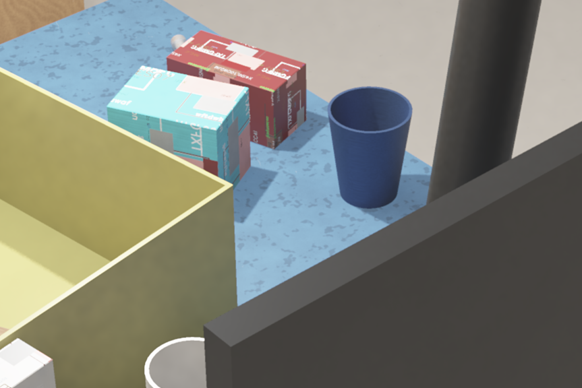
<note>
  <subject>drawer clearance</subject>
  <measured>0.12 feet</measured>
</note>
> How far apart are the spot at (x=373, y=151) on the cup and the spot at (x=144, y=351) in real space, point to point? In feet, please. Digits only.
1.1
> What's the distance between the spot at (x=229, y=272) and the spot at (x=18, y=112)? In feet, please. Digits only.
0.9
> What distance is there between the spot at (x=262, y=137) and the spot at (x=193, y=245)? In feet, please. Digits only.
1.2
